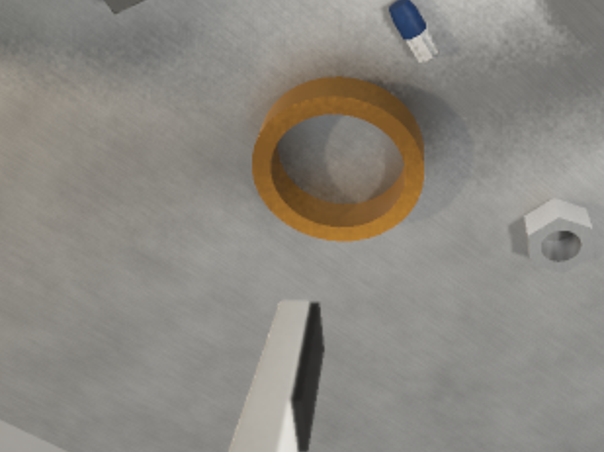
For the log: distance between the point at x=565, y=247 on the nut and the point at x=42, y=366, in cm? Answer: 38.9
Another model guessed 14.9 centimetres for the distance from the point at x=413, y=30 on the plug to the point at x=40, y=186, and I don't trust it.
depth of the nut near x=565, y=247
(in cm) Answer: 44
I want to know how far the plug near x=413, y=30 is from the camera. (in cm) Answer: 36.5
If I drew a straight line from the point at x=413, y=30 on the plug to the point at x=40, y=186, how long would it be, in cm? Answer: 25.4
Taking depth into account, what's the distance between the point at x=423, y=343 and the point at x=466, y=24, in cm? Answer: 23.9
